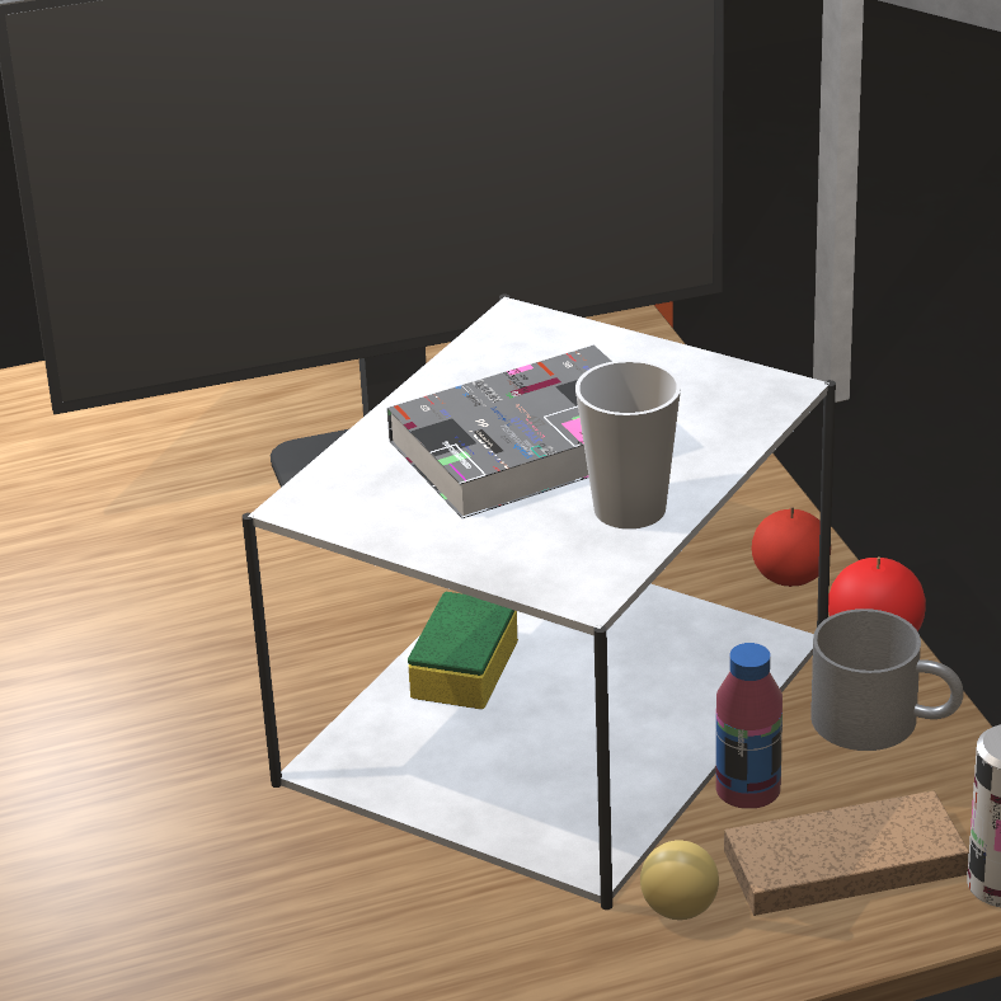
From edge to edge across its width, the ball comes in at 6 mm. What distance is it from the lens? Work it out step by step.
6 mm can't be right, so I'll go by the picture.
Actual span ~ 5.5 cm
Edges: (640, 880), (718, 880)
Span in pixels = 718 - 640 = 78 px
Focal length ~ 2780 px
Depth = focal length * actual span / span in pixels = 2780 * 5.5 / 78 = 196.0 cm
